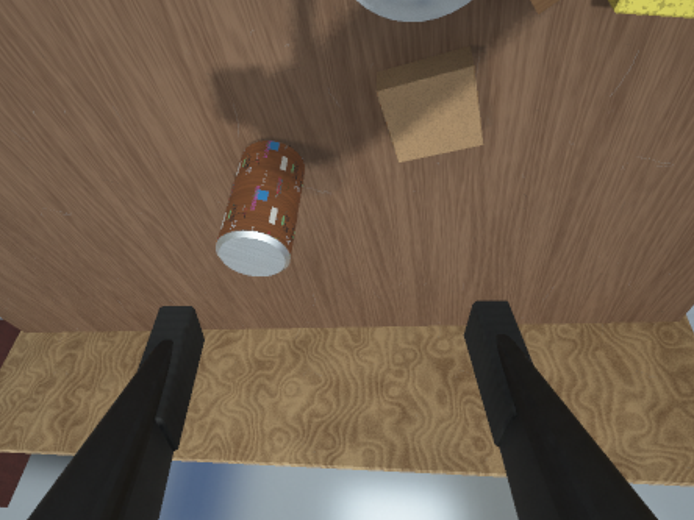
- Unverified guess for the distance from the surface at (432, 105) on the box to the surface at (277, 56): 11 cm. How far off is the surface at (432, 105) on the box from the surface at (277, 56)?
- Roughly 13 cm in a straight line.
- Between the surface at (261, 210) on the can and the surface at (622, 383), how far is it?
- It's about 55 cm.
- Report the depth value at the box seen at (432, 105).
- 37 cm from the camera.
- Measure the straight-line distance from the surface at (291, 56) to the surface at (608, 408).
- I get 59 cm.
